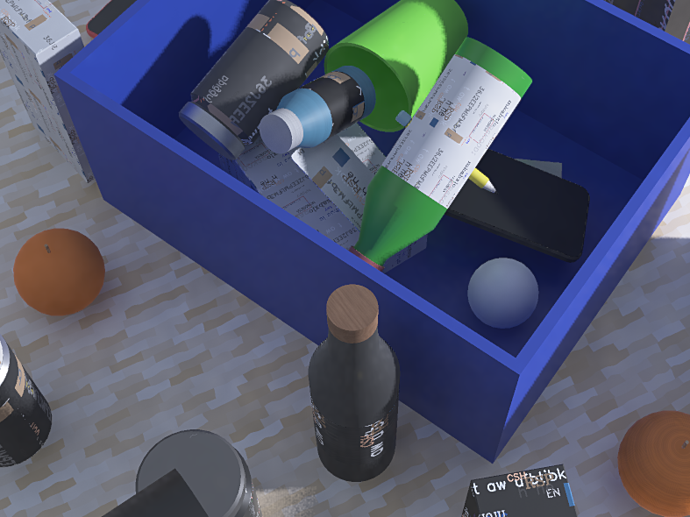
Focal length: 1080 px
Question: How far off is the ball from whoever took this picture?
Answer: Approximately 82.7 cm.

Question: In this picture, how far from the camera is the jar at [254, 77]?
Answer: Approximately 83.1 cm.

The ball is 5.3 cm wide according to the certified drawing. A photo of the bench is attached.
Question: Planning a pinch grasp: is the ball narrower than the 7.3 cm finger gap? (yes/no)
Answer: Yes.

